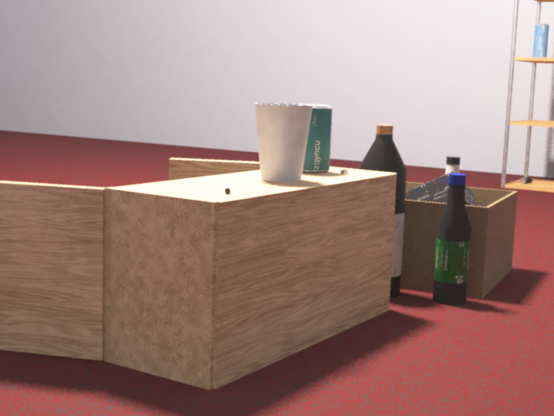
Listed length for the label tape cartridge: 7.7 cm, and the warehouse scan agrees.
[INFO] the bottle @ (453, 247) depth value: 153 cm
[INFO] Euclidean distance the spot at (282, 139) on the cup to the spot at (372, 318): 36 cm
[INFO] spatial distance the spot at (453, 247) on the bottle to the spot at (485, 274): 12 cm
